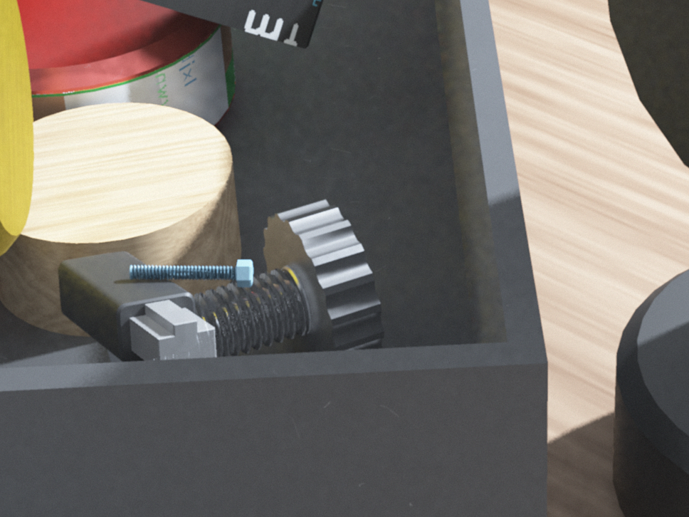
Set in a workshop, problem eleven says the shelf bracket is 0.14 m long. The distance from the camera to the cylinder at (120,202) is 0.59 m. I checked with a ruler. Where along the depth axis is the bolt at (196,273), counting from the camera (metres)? 0.514 m
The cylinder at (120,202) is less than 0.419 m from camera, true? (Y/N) N
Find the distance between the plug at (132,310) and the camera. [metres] 0.499 m
